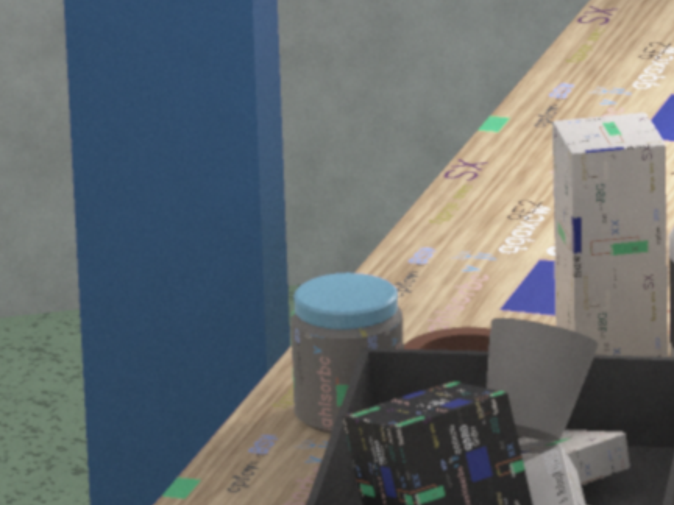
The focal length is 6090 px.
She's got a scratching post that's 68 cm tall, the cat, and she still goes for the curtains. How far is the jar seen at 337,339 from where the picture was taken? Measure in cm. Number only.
459
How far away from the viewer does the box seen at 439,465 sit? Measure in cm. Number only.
430
